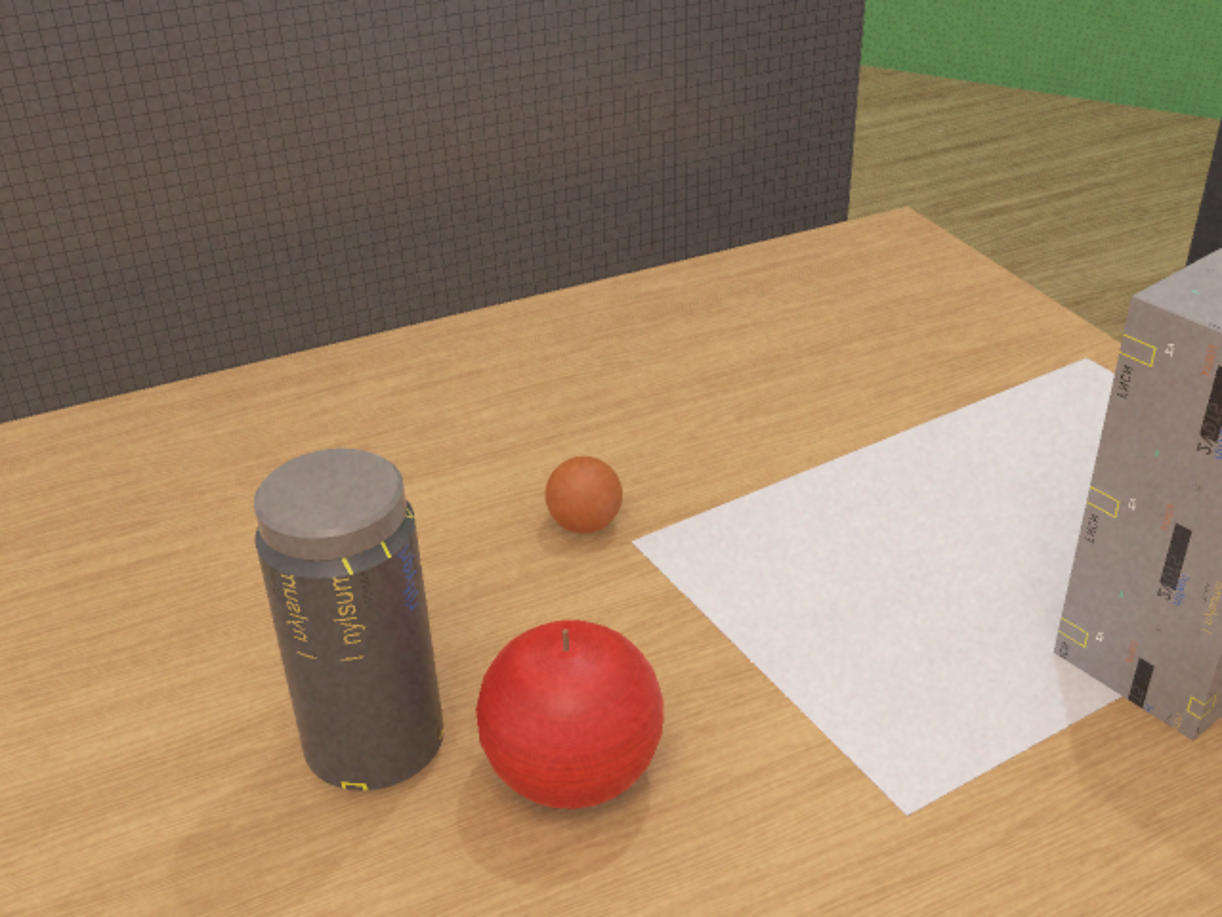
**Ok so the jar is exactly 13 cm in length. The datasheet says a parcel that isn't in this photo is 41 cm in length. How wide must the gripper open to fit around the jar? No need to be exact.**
5 cm.

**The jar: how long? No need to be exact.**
13 cm.

